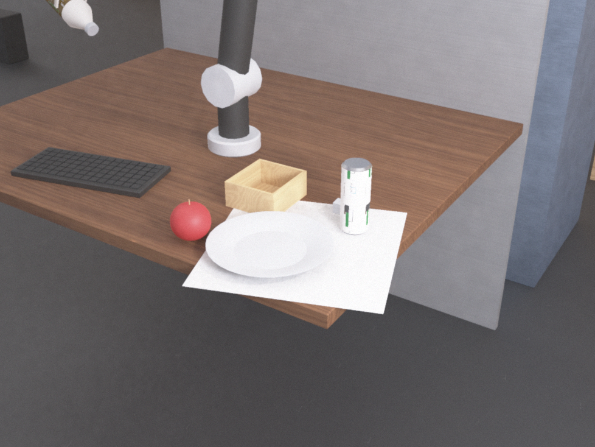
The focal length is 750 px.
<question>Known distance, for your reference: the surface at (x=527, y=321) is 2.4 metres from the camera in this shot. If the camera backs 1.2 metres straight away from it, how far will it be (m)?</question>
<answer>3.6</answer>
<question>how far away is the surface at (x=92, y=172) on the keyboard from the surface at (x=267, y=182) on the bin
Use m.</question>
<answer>0.4</answer>
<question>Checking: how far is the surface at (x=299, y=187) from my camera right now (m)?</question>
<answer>1.62</answer>
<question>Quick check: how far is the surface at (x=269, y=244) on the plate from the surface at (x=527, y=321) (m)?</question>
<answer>1.25</answer>
